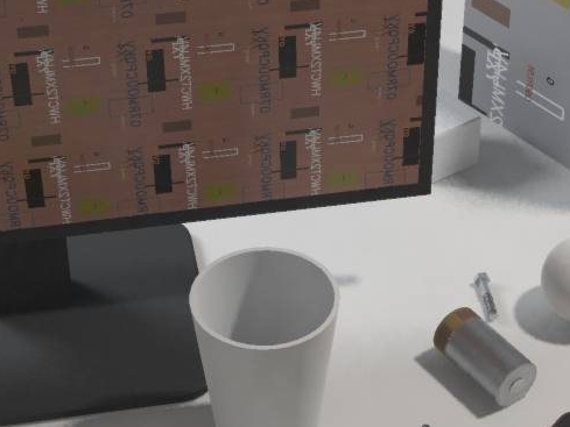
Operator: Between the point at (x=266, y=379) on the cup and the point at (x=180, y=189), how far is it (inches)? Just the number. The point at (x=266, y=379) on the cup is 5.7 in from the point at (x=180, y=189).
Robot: 5.7
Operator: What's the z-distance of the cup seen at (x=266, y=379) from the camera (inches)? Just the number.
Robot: 36.9
